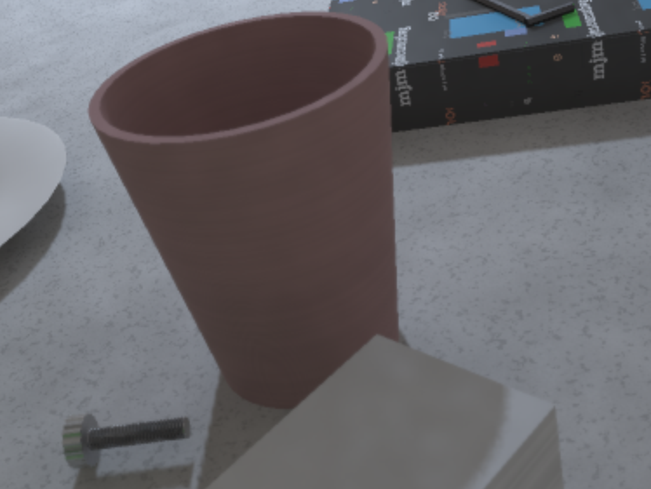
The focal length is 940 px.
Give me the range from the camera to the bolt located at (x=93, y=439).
0.253 m
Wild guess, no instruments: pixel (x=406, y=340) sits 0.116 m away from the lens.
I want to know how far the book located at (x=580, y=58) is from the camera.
0.363 m
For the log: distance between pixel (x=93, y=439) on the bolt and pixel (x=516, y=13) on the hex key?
0.244 m
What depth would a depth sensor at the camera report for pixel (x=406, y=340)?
0.276 m
